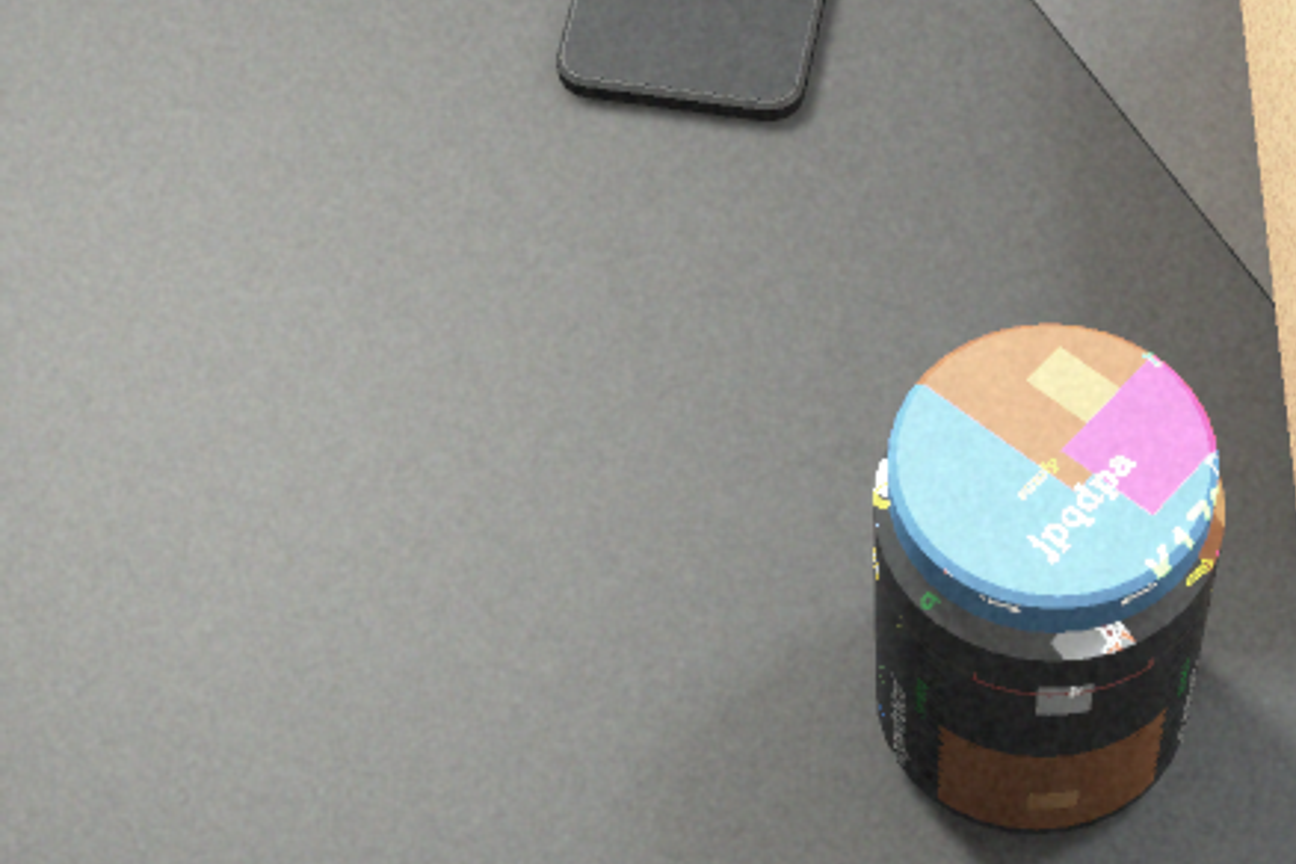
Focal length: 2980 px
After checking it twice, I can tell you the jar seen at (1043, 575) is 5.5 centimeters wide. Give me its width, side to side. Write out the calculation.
Actual span = 5.5 cm, as given
Answer: 5.5 cm
